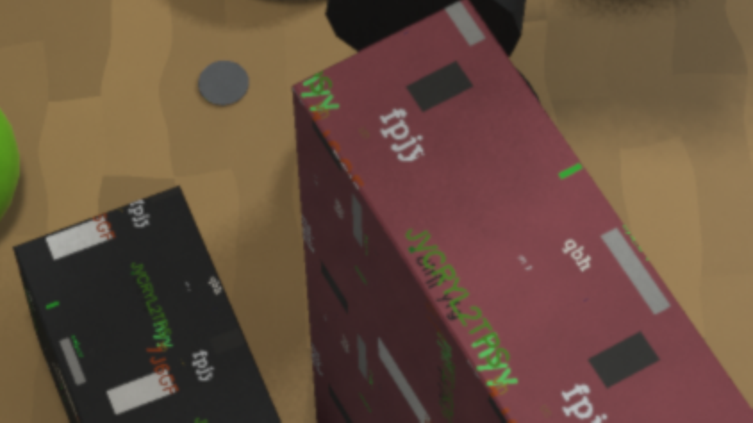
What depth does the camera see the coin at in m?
Roughly 1.141 m.
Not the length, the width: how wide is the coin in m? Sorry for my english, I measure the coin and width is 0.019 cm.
Roughly 0.019 m. The 0.019 cm figure must have the wrong number or unit.
